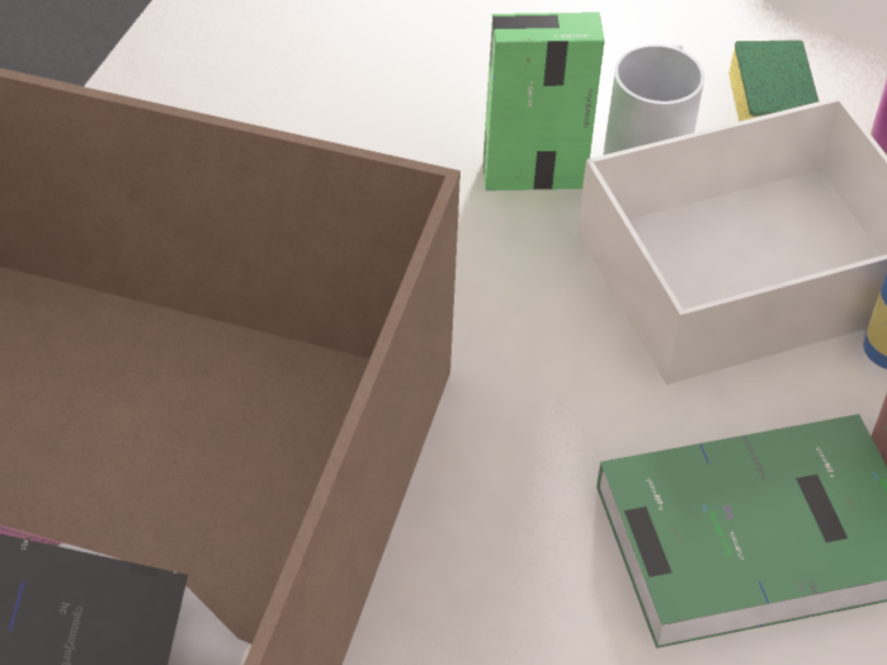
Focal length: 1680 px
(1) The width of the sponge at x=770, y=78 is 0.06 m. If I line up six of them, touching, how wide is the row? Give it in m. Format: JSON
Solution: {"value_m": 0.36}
